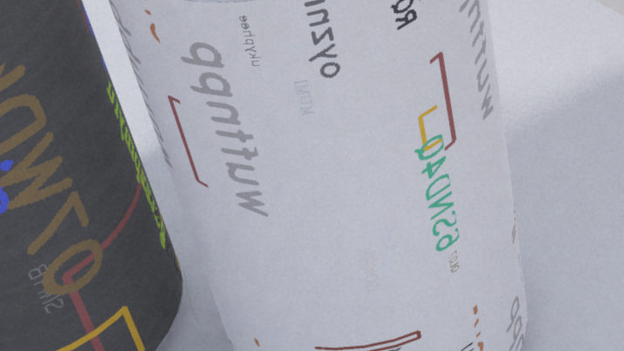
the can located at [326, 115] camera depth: 22.5 centimetres
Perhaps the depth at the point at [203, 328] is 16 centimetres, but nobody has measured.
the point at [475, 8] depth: 23.5 centimetres
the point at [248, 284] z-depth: 26 centimetres
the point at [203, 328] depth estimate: 32.3 centimetres
